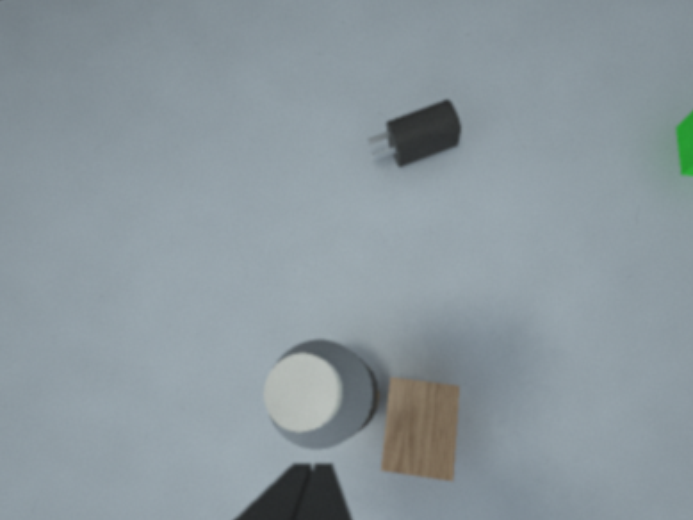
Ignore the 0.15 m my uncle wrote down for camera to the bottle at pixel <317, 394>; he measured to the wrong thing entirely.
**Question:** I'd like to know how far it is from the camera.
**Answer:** Approximately 0.185 m.

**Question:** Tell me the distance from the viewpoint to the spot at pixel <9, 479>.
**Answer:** Approximately 0.312 m.

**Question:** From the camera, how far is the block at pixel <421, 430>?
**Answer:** Approximately 0.257 m.

